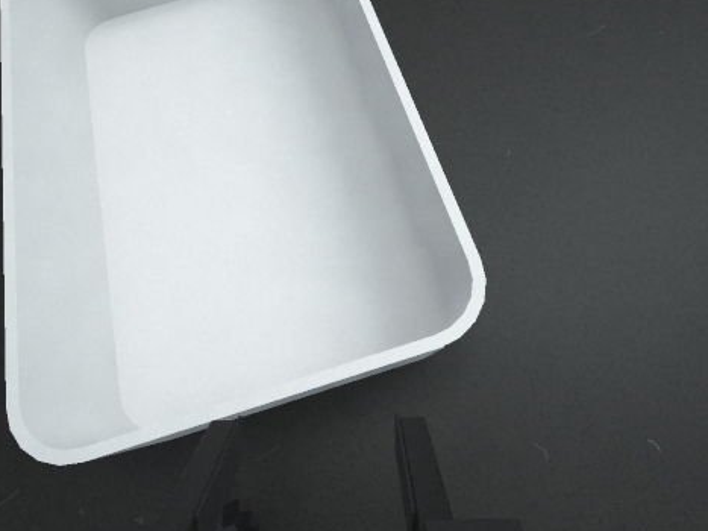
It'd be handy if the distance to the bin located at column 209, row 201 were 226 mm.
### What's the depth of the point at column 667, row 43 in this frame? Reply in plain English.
Measured from the camera, the point at column 667, row 43 is 206 mm away.

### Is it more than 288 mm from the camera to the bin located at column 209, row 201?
No

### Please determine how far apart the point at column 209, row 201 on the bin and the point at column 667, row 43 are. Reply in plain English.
Between the point at column 209, row 201 on the bin and the point at column 667, row 43, the distance is 252 mm.

